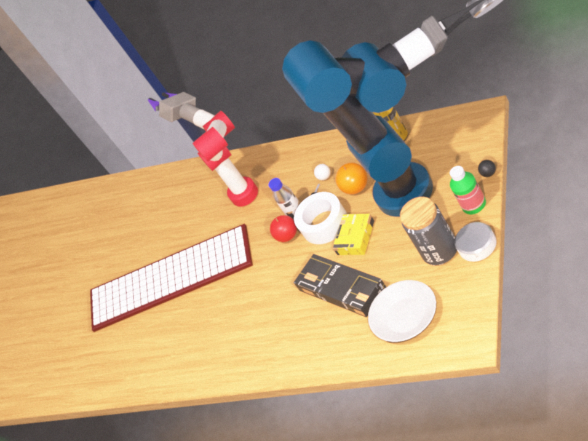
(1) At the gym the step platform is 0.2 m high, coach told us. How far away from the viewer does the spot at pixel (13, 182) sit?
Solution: Around 4.73 m.
